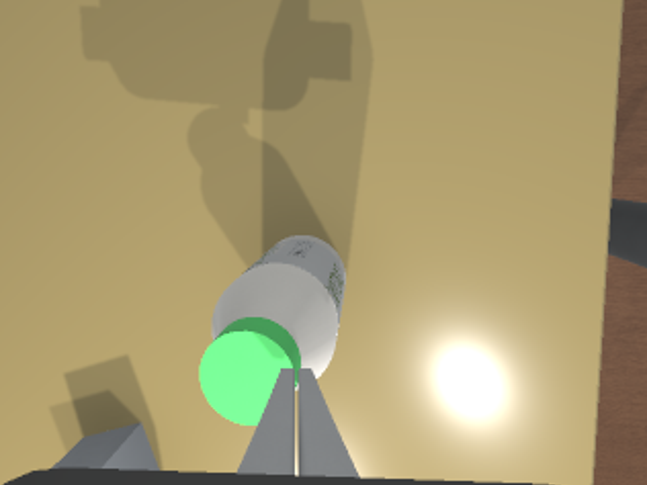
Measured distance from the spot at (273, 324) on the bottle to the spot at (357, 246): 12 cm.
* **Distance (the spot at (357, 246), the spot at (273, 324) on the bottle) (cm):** 12
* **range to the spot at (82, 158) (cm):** 26
